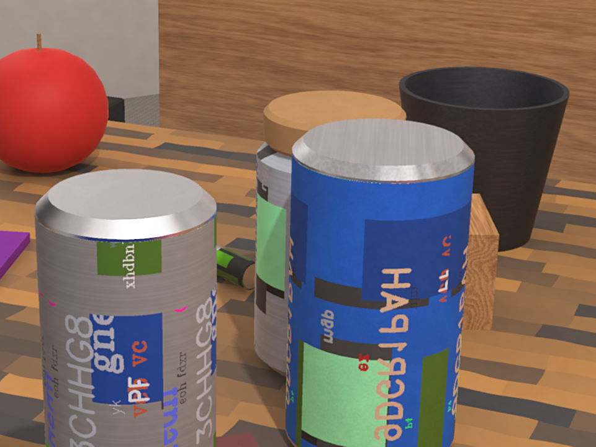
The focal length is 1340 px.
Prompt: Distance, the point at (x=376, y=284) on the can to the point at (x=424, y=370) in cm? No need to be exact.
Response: Around 4 centimeters.

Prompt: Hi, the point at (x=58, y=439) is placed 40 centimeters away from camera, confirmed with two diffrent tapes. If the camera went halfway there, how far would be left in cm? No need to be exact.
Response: 20 centimeters.

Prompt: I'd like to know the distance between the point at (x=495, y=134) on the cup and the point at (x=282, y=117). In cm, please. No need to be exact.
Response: Around 18 centimeters.

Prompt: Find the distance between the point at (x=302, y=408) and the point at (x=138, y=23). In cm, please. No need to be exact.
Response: Around 379 centimeters.

